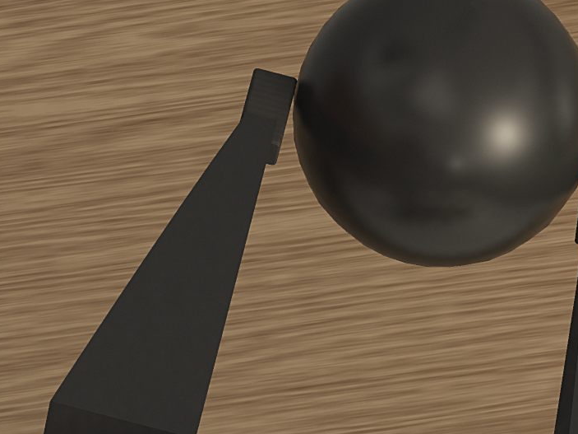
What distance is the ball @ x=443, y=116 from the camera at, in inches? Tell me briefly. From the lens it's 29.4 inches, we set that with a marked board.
29.4 inches from the camera.
